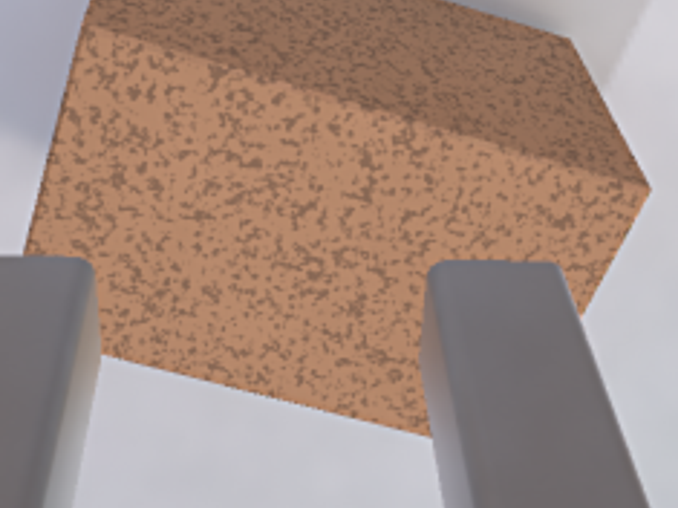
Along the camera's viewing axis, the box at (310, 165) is 18 cm out.
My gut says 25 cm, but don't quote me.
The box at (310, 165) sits 18 cm from the camera.
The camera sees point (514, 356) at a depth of 11 cm.
